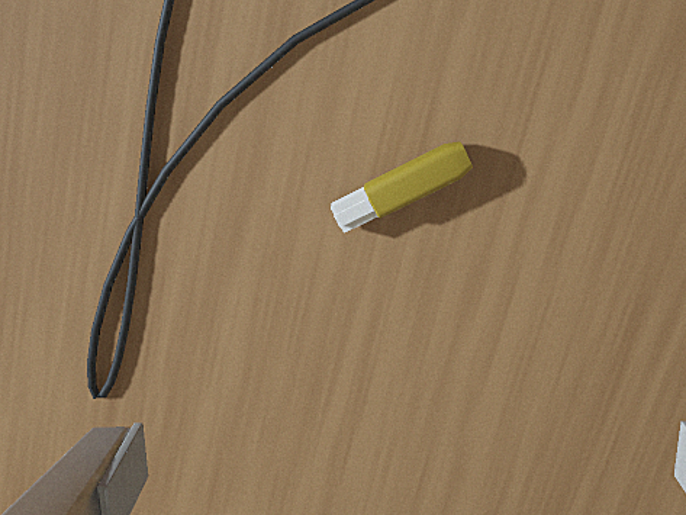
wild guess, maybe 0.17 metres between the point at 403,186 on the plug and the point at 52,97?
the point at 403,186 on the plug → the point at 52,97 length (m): 0.14
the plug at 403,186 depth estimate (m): 0.266
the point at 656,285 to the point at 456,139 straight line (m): 0.103
